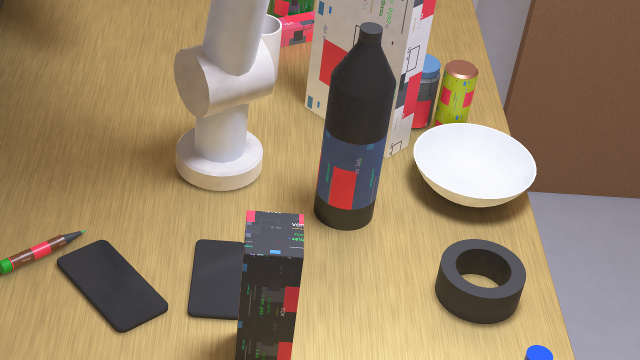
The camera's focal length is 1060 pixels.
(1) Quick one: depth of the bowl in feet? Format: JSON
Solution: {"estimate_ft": 5.5}
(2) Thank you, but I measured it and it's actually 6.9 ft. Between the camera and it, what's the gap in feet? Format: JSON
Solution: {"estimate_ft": 6.9}
